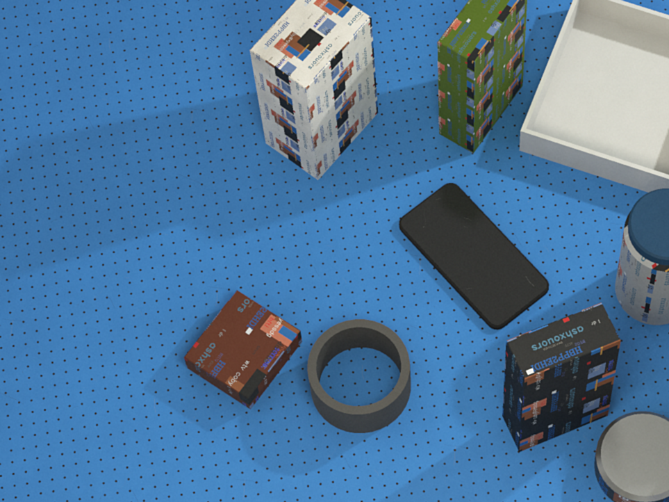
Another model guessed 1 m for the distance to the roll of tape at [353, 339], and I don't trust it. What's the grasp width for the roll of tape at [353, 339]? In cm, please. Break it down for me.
Distance ≈ 197.3 cm
Opposite edges: (310, 384), (410, 367)
Size in pixels = √((410 − 310)² + (384 − 367)²) = 101 px
Focal length ≈ 2220 px
Real size = distance × size in pixels / focal length = 197.3 × 101 / 2220 = 9.0 cm
